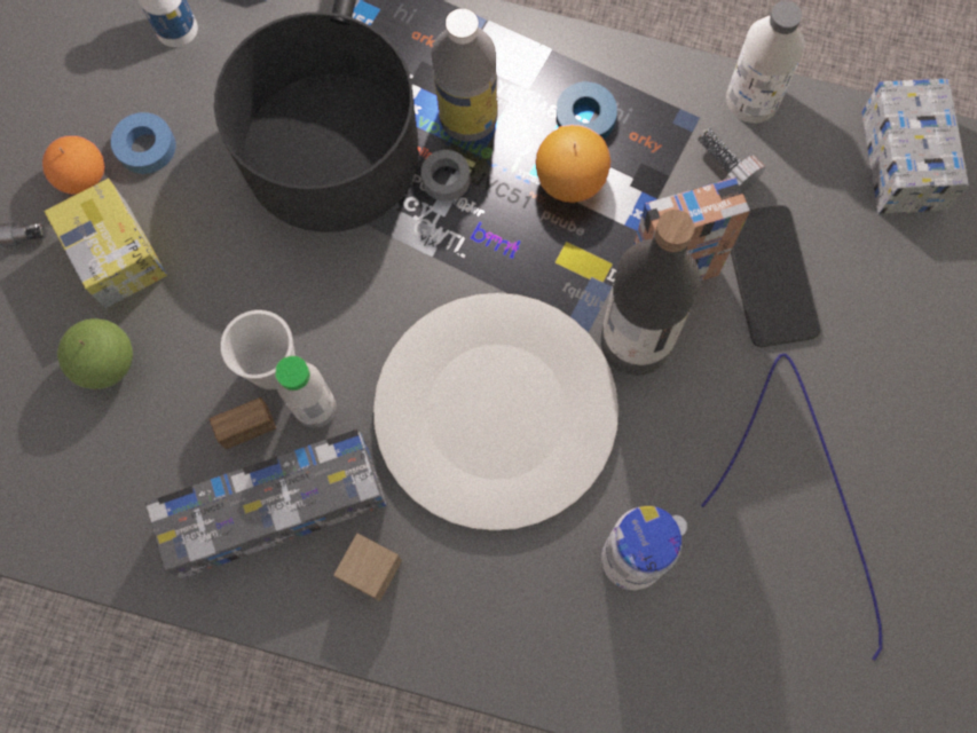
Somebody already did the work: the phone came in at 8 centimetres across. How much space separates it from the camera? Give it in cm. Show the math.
Actual size ~ 8.0 cm (as stated)
Edges: (738, 284), (804, 268)
Apparent size = sqrt((804 - 738)**2 + (284 - 268)**2) = 68 px
Focal length ~ 1150 px
Distance from the camera = focal length * actual size / apparent size = 1150 * 8.0 / 68 = 135.3 cm
